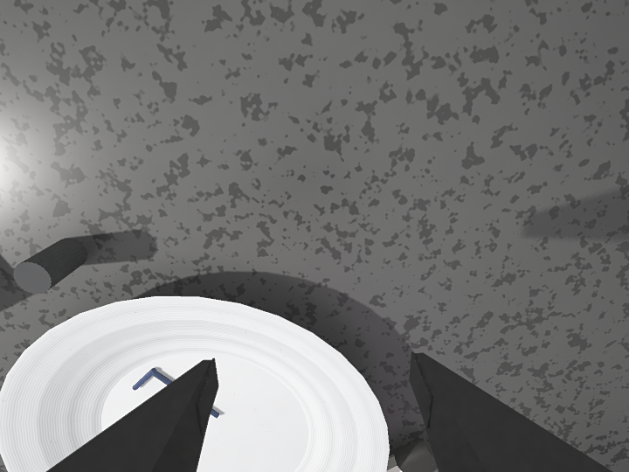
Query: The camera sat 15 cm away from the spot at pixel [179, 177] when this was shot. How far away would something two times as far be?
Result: 30 cm
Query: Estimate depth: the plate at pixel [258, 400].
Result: 19.1 cm
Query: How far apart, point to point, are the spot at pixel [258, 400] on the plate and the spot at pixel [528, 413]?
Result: 15.4 cm
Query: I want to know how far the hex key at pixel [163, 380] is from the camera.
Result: 18.2 cm
